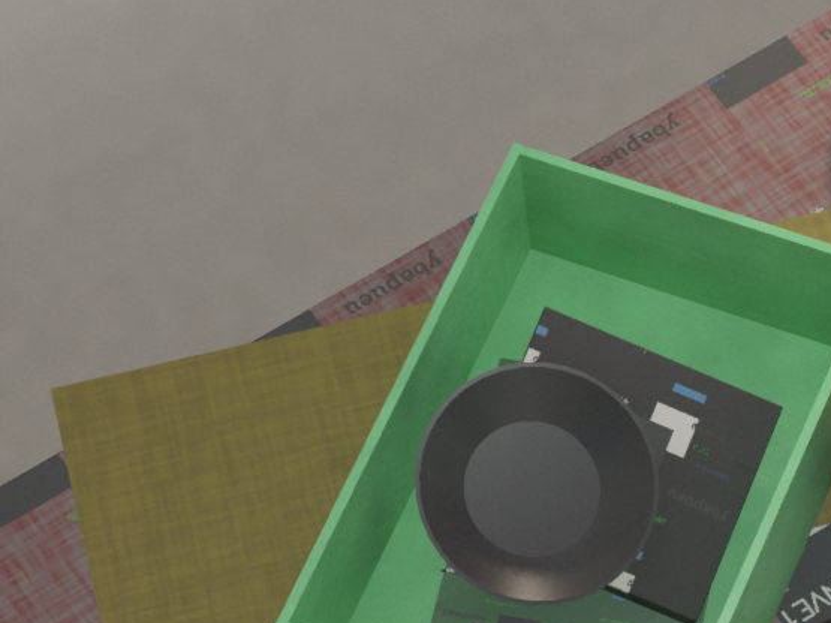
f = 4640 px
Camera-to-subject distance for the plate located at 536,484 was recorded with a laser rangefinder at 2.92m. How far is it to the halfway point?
1.46m
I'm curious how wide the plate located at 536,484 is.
0.15m
